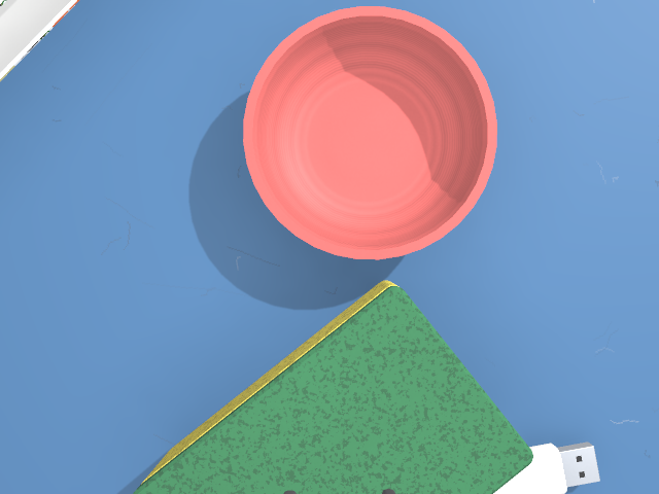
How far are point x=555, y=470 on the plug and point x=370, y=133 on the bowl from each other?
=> 127 mm
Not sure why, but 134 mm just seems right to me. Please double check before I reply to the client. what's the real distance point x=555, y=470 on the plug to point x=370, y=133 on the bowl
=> 127 mm
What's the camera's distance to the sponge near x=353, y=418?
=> 165 mm
